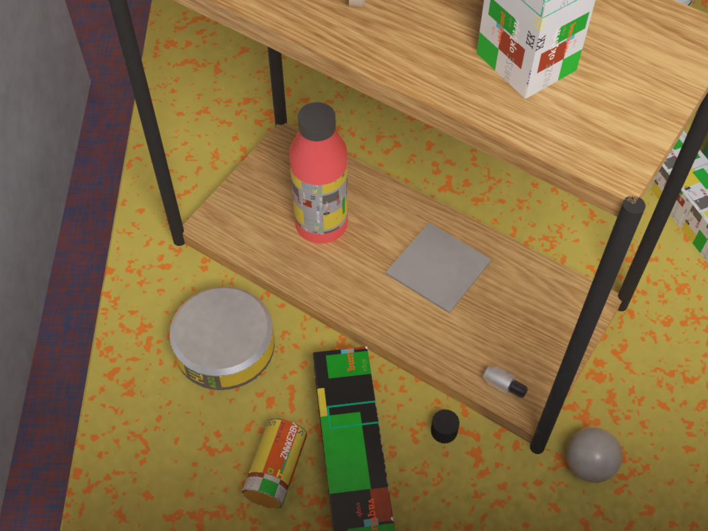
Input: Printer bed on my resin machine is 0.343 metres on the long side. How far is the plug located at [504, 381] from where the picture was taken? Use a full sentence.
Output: In camera coordinates, the plug located at [504, 381] has a depth of 0.781 metres.
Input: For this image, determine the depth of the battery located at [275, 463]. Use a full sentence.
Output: The camera sees the battery located at [275, 463] at a depth of 0.741 metres.
